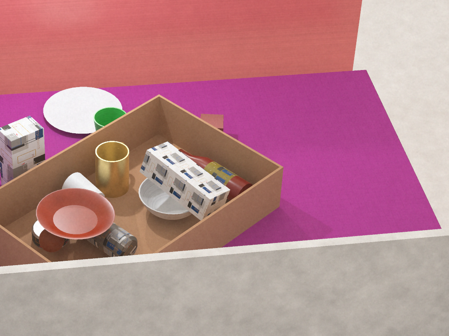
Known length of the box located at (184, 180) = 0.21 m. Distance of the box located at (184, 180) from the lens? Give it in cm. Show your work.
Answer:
True size ≈ 21.0 cm (your figure)
Edge pixels: (146, 151), (219, 208)
Apparent size = sqrt((219 - 146)^2 + (208 - 151)^2) = 93 px
Focal length ≈ 1300 px
Distance from the camera = focal length * true size / apparent size = 1300 * 21.0 / 93 = 293.5 cm
